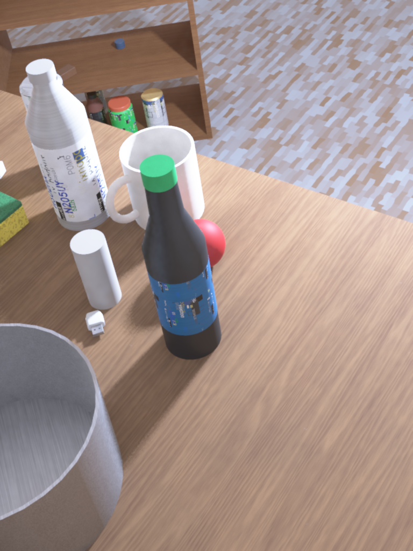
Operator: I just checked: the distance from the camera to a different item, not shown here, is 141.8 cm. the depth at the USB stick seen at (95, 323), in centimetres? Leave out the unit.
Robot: 85.7
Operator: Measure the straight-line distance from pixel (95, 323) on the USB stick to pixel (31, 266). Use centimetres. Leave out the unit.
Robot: 13.9
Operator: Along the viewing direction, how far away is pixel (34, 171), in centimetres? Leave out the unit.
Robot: 107.1
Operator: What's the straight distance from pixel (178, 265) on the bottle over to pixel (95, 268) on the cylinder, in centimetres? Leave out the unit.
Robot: 14.8
